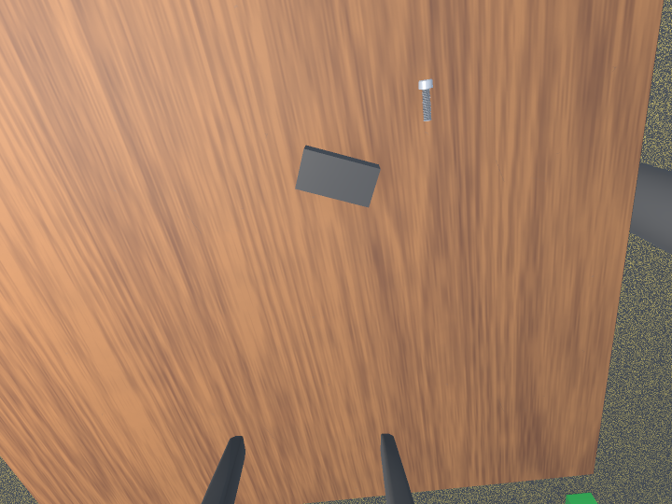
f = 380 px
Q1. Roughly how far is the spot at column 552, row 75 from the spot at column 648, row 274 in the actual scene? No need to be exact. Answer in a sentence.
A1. The segment joining the spot at column 552, row 75 and the spot at column 648, row 274 has a length of 141 centimetres.

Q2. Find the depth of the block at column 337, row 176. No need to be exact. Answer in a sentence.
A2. The distance between the lens and the block at column 337, row 176 is 36 centimetres.

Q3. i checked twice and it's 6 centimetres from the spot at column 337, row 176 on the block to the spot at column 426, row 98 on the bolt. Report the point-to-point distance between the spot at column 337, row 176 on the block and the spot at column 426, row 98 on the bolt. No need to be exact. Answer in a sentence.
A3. The vector from the spot at column 337, row 176 on the block to the spot at column 426, row 98 on the bolt has a length of 6 centimetres.

